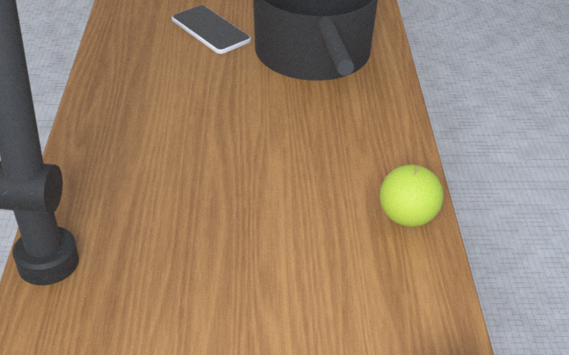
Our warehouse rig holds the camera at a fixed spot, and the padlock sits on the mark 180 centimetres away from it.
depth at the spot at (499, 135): 217.9 centimetres
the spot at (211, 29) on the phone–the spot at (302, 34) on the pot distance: 21.4 centimetres
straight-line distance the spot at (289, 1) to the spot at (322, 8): 6 centimetres
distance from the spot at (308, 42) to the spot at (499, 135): 119.7 centimetres
